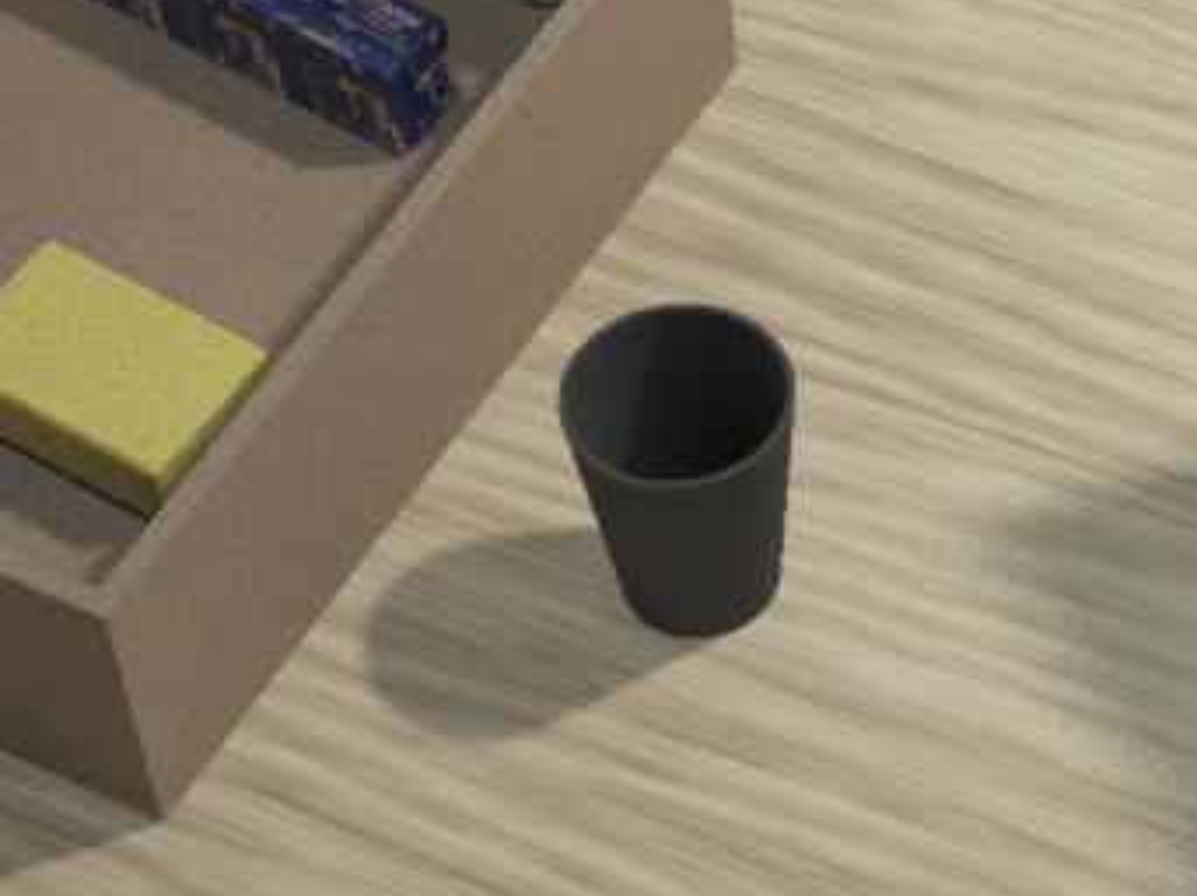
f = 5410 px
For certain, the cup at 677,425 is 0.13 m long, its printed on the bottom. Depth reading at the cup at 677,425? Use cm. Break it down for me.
Actual size = 13.0 cm (as stated)
Edge pixels: (675, 306), (675, 635)
Size in pixels = 635 − 306 = 329 px
Depth = focal length × actual size / size in pixels = 5410 × 13.0 / 329 = 213.8 cm
